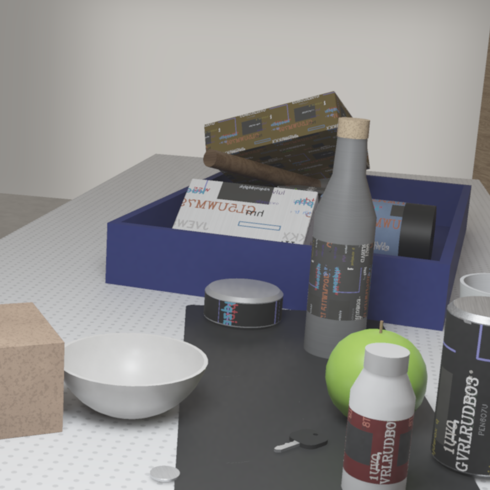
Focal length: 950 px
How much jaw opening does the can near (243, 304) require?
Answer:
3.3 inches
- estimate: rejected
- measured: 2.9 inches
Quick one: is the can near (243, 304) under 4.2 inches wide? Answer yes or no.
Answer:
Yes
